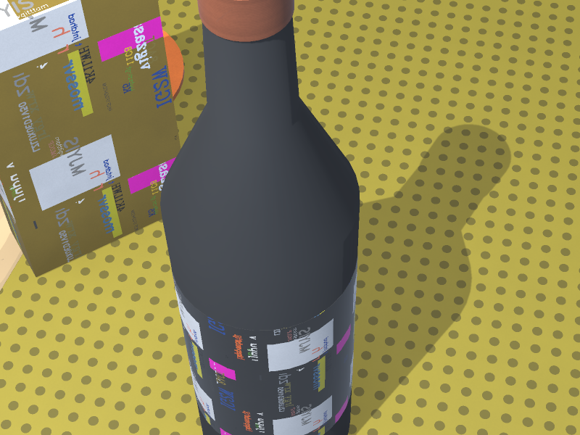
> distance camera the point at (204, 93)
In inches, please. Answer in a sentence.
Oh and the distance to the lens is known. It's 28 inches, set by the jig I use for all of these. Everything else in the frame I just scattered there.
The stated value is 28 inches.
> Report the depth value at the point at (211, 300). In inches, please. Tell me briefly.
17.1 inches from the camera.
